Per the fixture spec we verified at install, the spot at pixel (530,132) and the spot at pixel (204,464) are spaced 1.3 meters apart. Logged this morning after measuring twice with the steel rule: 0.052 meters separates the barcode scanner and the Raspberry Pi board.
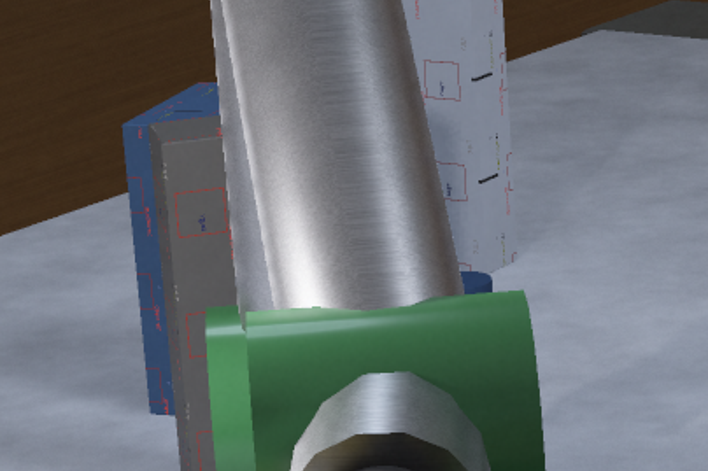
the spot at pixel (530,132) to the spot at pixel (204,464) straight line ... 1.3 meters
